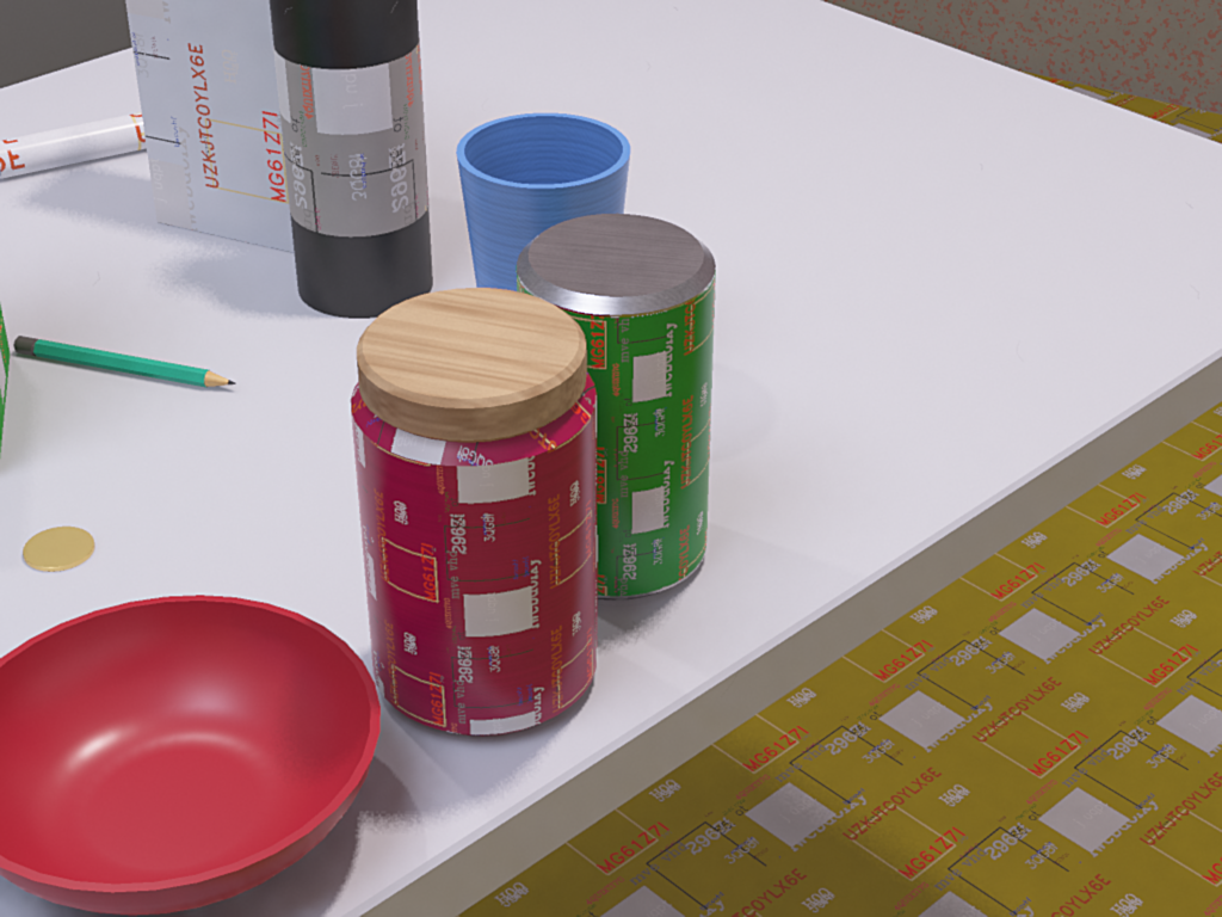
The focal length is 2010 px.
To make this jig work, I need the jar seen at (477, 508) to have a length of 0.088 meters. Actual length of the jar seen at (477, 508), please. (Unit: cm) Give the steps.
Depth ~ 63.1 cm
Endpoints: (473, 288), (475, 734)
Apparent size = sqrt((475 - 473)**2 + (734 - 288)**2) = 446 px
Actual size = depth * apparent size / focal length = 63.1 * 446 / 2010 = 14.0 cm
